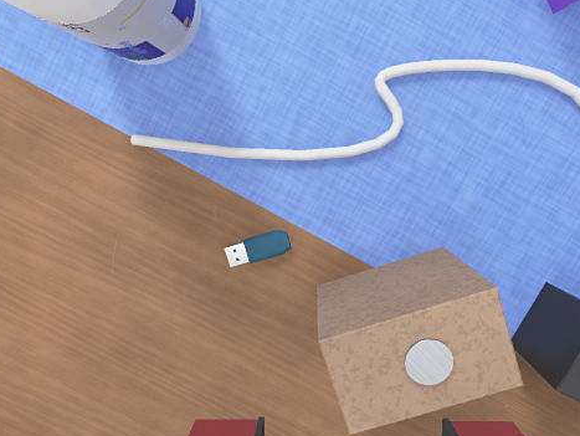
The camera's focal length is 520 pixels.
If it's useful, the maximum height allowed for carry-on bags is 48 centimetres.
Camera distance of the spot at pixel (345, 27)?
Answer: Approximately 28.8 centimetres.
